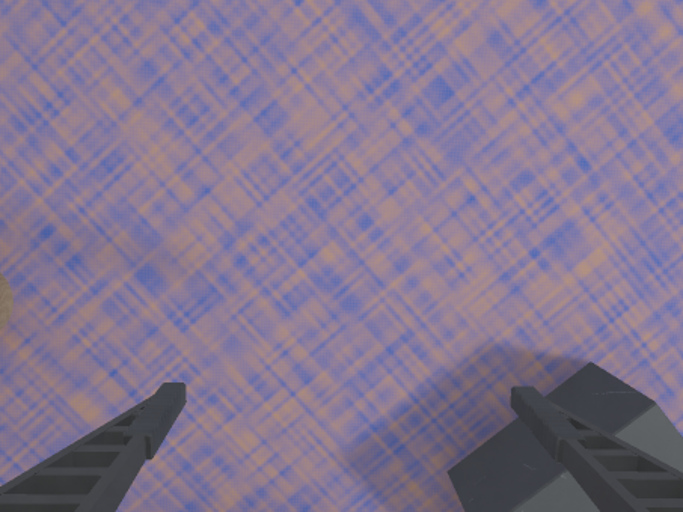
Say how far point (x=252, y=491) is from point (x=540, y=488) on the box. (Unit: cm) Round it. 16
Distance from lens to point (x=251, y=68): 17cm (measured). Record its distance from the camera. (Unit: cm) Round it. 17
